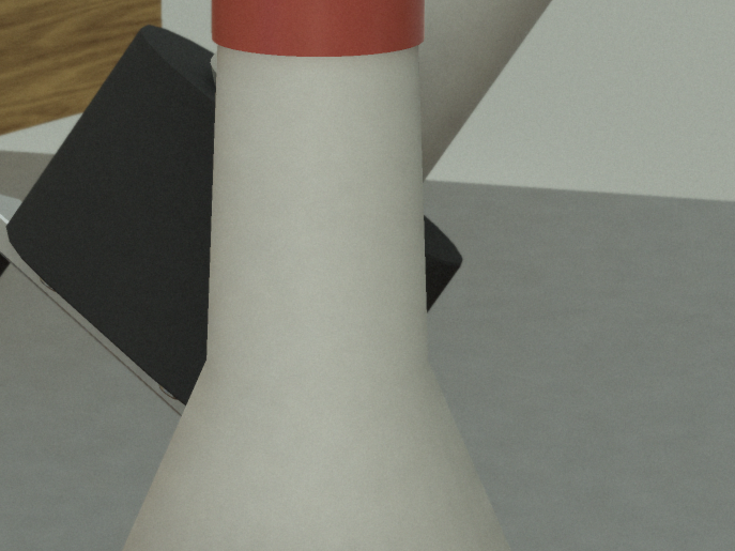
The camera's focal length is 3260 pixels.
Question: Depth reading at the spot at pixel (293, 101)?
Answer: Seen from the camera, the spot at pixel (293, 101) lies at a depth of 17.6 in.

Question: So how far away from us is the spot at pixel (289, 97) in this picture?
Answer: Measured from the camera, the spot at pixel (289, 97) is 17.6 in away.

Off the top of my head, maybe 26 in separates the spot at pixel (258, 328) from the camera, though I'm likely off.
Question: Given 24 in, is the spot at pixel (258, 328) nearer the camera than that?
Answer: Yes

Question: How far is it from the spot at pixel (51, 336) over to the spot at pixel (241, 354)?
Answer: The Euclidean distance from the spot at pixel (51, 336) to the spot at pixel (241, 354) measures 143.1 in.

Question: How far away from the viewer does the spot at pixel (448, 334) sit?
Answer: The camera sees the spot at pixel (448, 334) at a depth of 161.2 in.

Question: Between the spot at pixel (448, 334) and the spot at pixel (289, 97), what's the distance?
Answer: Taking depth into account, the spot at pixel (448, 334) and the spot at pixel (289, 97) are 143.7 in apart.

